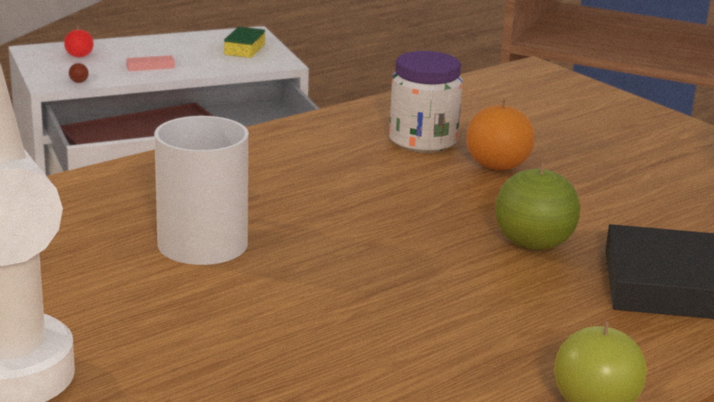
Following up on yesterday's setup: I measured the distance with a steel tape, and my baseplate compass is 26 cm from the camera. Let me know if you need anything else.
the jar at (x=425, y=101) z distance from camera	137.3 cm
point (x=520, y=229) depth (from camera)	117.3 cm
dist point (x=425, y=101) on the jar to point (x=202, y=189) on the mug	34.1 cm
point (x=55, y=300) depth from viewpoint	108.4 cm
